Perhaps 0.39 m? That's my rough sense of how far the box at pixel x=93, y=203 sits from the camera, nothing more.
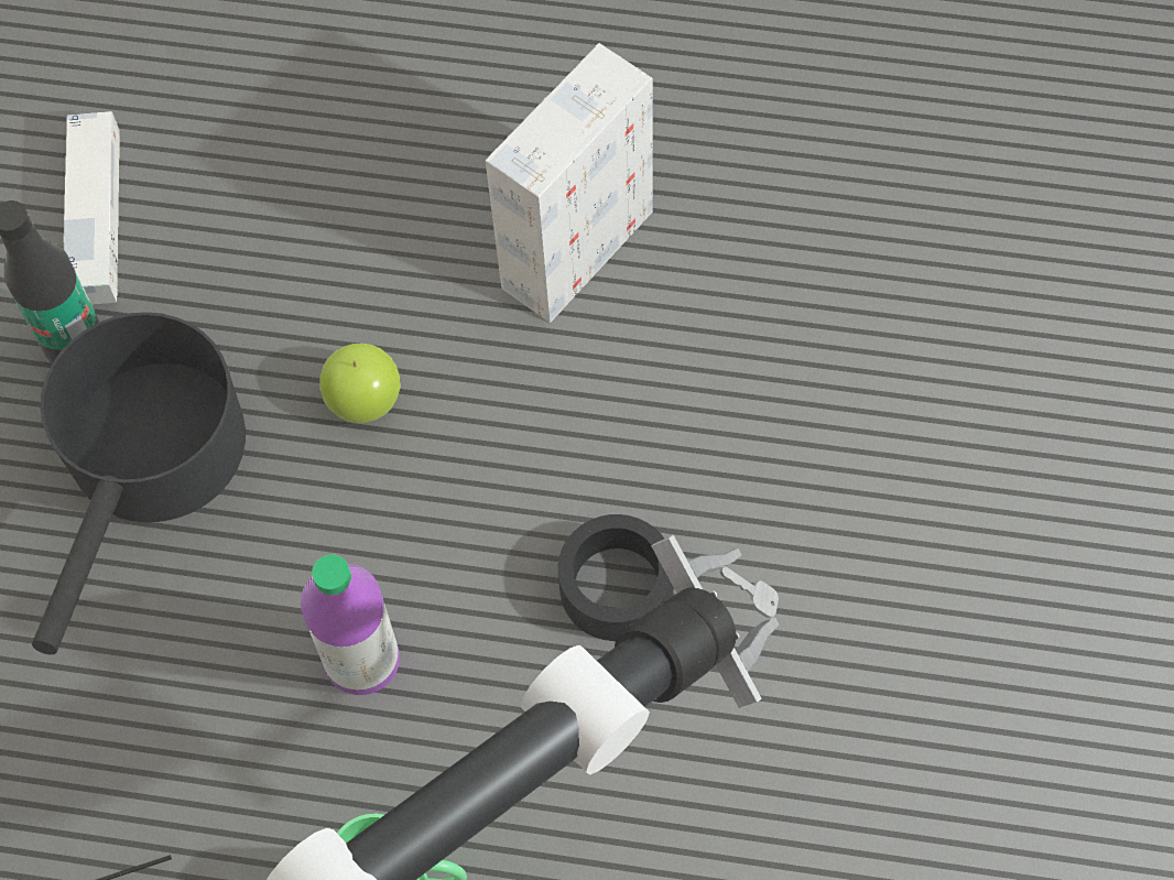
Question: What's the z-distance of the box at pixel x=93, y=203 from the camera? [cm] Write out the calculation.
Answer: Actual span ≈ 5.2 cm
Edge pixels: (63, 207), (117, 207)
Span in the image = 117 − 63 = 54 px
Focal length ≈ 2190 px
Distance = focal length × actual span / span in the image = 2190 × 5.2 / 54 = 210.9 cm
